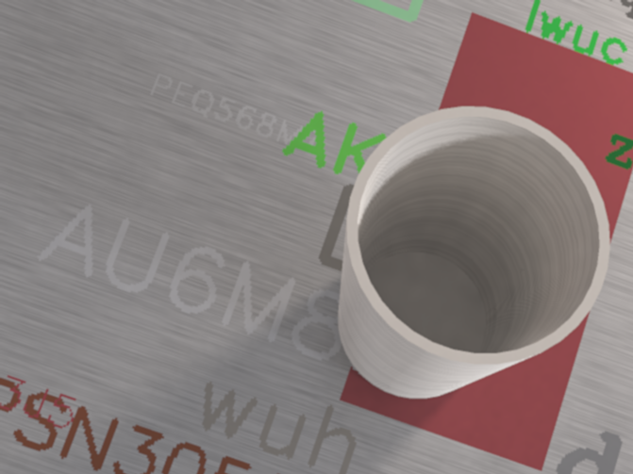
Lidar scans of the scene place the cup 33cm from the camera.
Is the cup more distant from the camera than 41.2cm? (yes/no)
No.
